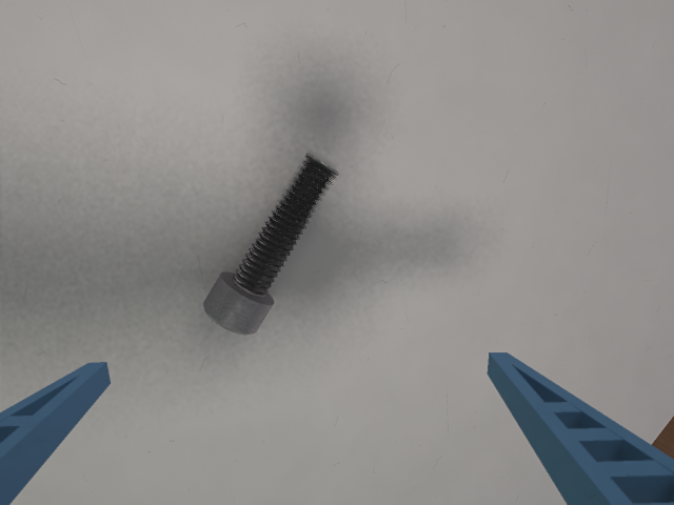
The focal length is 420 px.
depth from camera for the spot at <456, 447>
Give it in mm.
~309 mm
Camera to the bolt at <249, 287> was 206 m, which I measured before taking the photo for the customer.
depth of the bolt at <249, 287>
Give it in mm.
About 206 mm, going by the photo. Is 206 m a typo?
